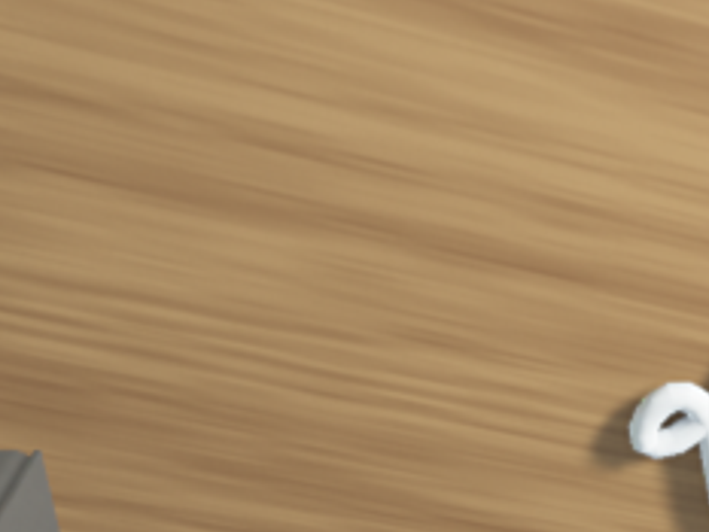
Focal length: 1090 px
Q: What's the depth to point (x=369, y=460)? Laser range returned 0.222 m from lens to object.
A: 0.222 m
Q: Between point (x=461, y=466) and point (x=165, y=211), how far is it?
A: ~0.077 m
